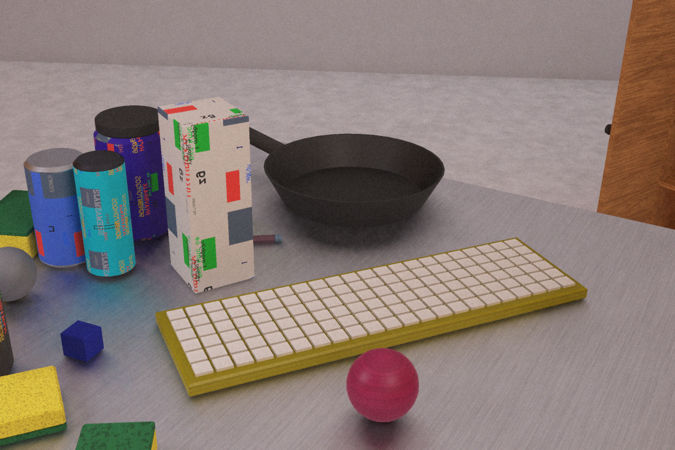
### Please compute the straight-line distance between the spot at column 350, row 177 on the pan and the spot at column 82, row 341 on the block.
approximately 508 mm

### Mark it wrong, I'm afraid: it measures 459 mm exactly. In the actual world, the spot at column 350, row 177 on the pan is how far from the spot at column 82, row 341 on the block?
459 mm

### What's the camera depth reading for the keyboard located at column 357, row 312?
approximately 745 mm

